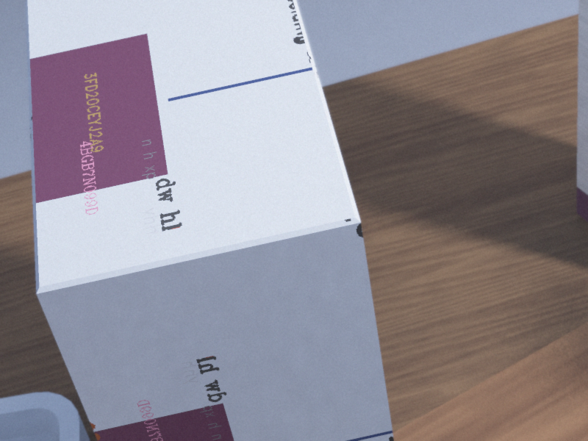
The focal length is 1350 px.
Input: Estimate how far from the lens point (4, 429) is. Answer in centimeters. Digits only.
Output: 46.9
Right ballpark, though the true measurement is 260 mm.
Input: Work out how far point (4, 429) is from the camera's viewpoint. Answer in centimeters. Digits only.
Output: 26
